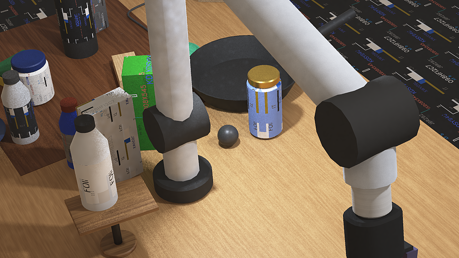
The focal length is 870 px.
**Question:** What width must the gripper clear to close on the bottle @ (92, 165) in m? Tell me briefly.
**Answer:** That'd be about 0.06 m.

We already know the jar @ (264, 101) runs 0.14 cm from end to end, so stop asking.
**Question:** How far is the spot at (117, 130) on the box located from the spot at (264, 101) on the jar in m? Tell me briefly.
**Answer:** It comes to 0.28 m.

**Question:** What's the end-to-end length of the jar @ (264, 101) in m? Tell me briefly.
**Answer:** Roughly 0.14 m. The 0.14 cm figure must have the wrong number or unit.

